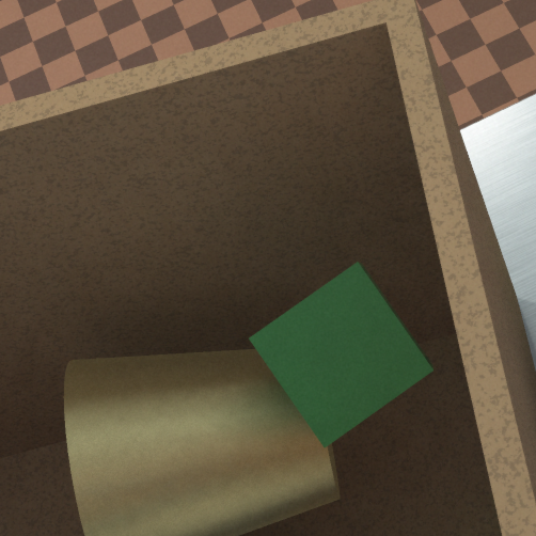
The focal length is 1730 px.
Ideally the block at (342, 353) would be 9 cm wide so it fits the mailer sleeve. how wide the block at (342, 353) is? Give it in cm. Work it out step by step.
Distance from the camera ~ 59.3 cm
Edges: (286, 393), (398, 314)
Size in pixels = sqrt((398 - 286)**2 + (393 - 314)**2) = 137 px
Physical size = distance from the camera * size in pixels / focal length = 59.3 * 137 / 1730 = 4.7 cm
